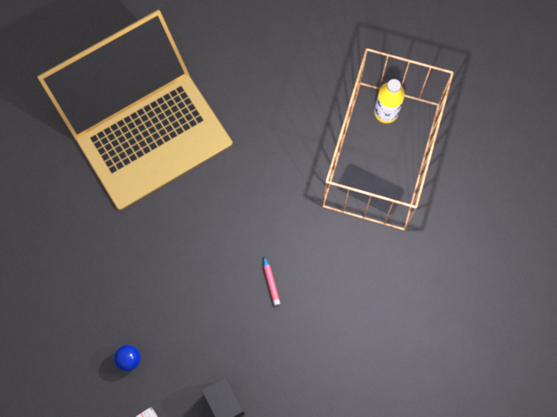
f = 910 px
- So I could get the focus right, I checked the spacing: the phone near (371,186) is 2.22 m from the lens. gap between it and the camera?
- 2.22 m
